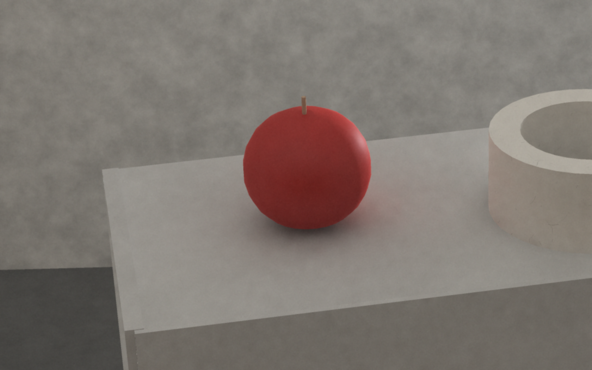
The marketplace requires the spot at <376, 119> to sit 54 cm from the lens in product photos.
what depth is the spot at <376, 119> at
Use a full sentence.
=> Measured from the camera, the spot at <376, 119> is 352.8 cm away.
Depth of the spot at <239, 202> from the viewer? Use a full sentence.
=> The spot at <239, 202> is at a depth of 101.1 cm.
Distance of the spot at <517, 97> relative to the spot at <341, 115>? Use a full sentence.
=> The spot at <341, 115> and the spot at <517, 97> are 257 cm apart.
